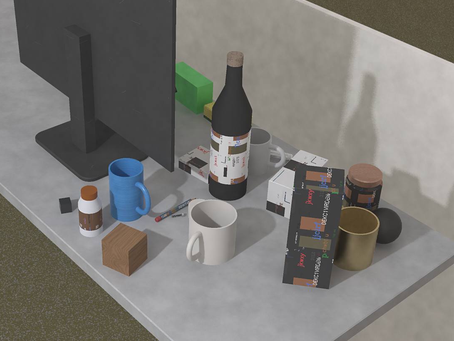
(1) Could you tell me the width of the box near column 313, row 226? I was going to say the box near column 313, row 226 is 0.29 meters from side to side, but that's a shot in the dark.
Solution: Somewhere near 0.08 meters.
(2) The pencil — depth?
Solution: 1.55 meters.
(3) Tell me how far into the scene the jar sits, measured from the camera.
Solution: Its depth is about 1.48 meters.
